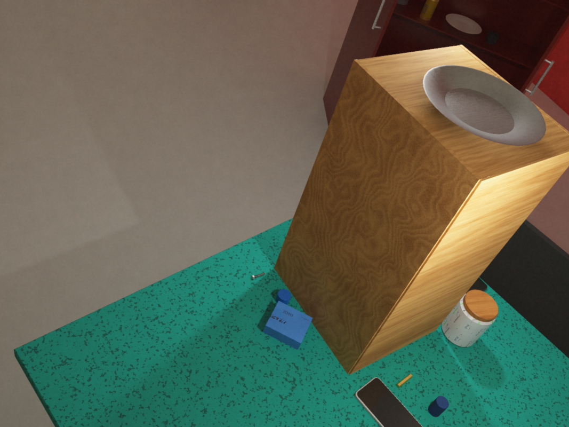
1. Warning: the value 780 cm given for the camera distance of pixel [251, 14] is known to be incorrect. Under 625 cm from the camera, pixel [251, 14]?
yes
